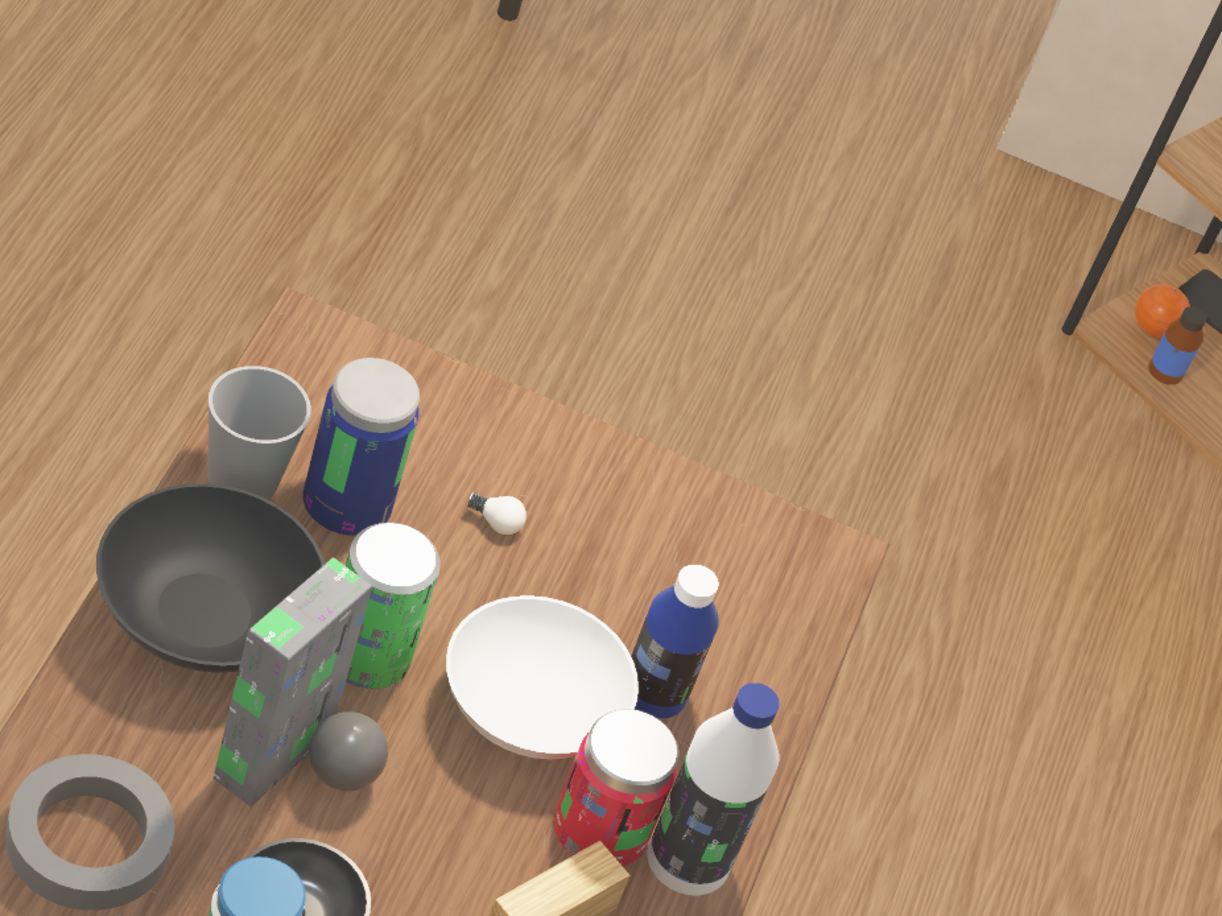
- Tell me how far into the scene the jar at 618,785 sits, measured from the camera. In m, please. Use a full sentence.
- The range from the camera to the jar at 618,785 is 2.26 m.
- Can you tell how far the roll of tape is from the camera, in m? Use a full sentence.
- The roll of tape has a depth from the camera of 2.2 m.
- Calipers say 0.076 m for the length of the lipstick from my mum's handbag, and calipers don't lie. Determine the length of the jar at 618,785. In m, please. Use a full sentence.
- Along its longest axis, the jar at 618,785 measures 0.1 m.
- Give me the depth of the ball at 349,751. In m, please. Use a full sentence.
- Relative to the camera, the ball at 349,751 sits at a depth of 2.29 m.
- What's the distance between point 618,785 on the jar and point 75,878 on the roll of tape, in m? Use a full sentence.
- The direct distance between point 618,785 on the jar and point 75,878 on the roll of tape works out to 0.38 m.
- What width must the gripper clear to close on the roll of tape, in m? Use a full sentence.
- The true width of the roll of tape is 0.11 m.
